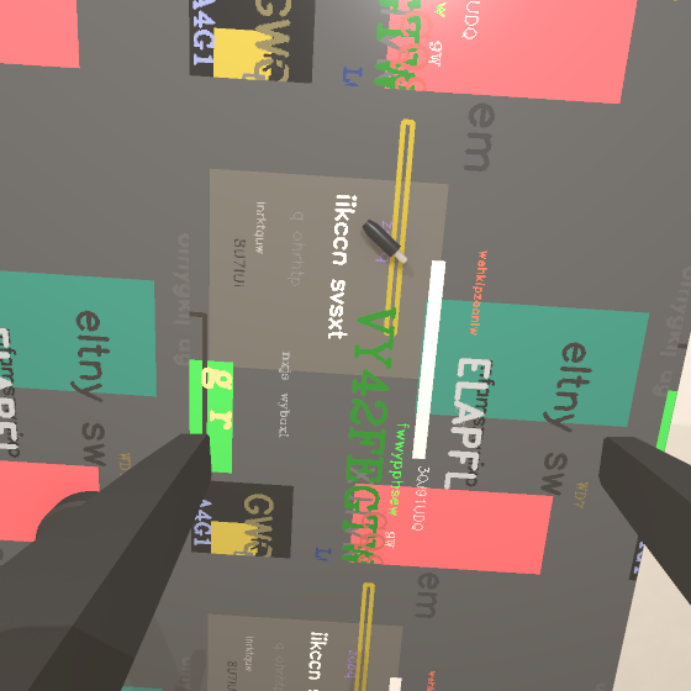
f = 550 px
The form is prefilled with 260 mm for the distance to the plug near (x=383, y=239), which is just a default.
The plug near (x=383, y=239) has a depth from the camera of 415 mm.
